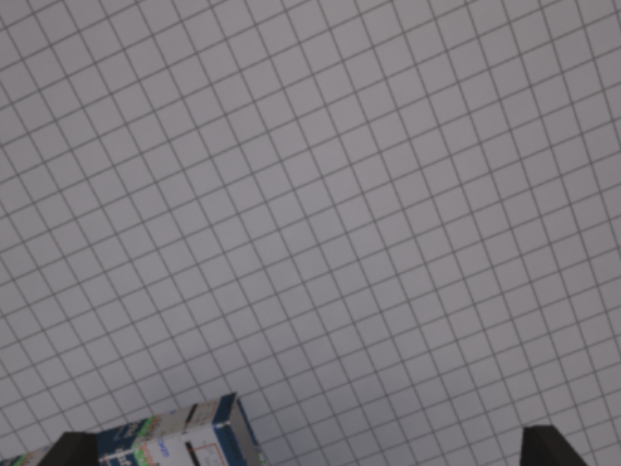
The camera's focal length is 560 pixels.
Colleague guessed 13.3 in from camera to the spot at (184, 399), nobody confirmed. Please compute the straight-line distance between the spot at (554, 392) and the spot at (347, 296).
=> They're about 4.6 in apart.
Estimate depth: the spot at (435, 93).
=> Estimated at 9.8 in.
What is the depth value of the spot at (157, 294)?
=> Depth: 10.8 in.
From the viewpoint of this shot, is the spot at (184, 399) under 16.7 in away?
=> Yes
